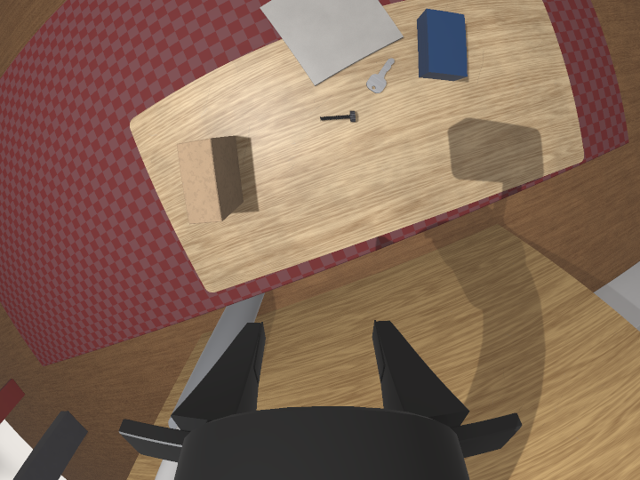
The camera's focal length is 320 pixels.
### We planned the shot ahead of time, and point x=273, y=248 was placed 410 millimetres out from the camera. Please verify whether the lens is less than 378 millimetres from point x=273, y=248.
nope

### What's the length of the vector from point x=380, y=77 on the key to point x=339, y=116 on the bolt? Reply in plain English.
It comes to 69 millimetres.

